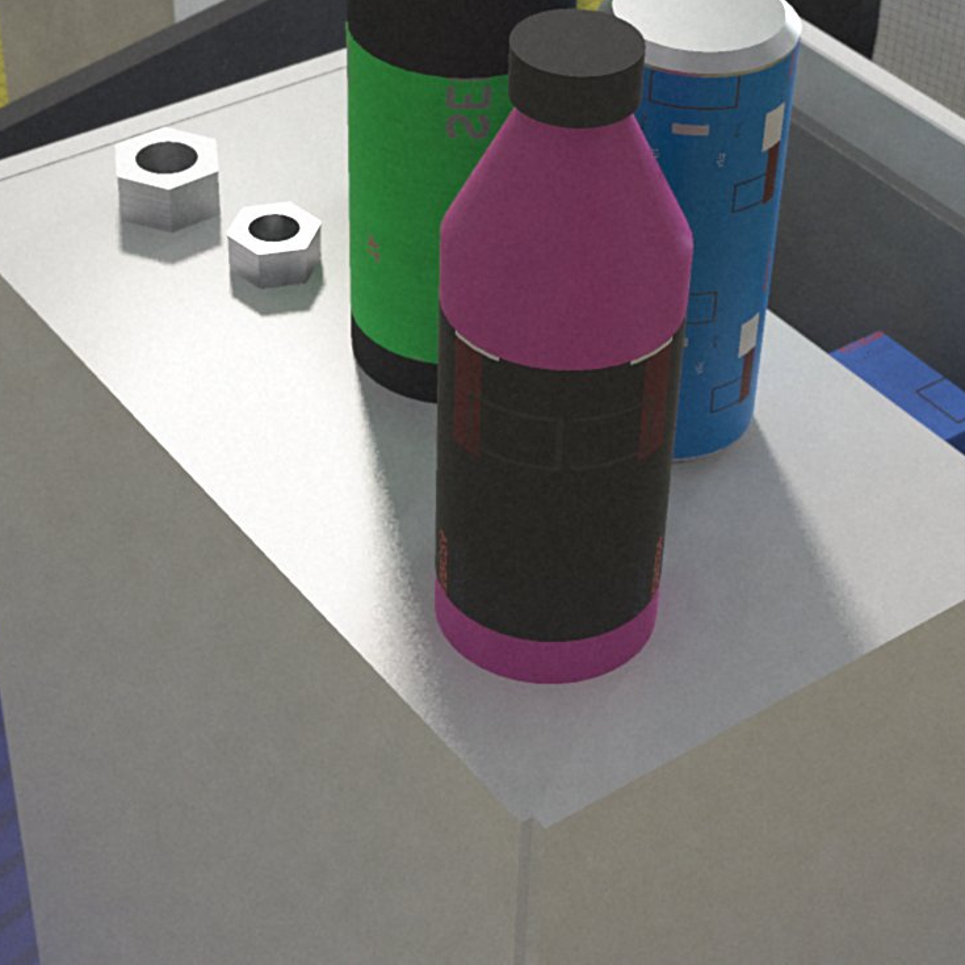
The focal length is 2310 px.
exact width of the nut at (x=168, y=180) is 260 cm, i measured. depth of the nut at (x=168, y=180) 73.6 cm.
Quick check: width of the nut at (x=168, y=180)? About 3.1 cm, going by the photo. Is 260 cm a typo?
